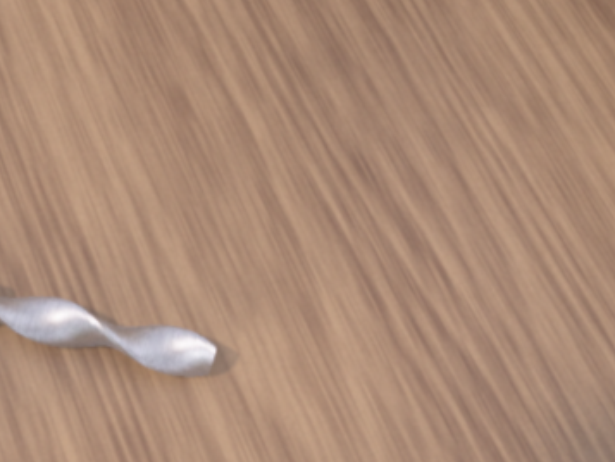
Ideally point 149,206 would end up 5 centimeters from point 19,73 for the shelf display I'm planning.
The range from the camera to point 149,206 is 17 centimeters.
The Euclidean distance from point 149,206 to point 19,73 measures 4 centimeters.
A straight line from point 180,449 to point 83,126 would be 7 centimeters long.
